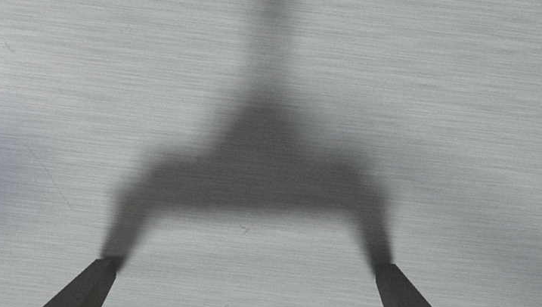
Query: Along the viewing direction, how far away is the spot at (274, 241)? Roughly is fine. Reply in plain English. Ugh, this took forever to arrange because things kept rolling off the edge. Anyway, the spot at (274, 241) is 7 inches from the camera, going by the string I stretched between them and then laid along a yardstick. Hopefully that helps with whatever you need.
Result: The camera is 7 inches from the spot at (274, 241).
